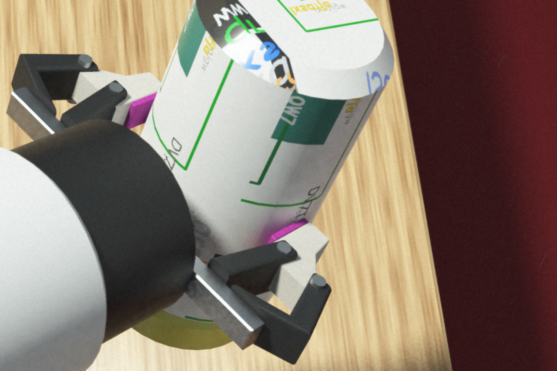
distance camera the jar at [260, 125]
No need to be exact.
Approx. 37 cm.
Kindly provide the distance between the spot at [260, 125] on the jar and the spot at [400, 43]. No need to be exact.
Approx. 108 cm.
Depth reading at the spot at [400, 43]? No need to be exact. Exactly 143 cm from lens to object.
143 cm.
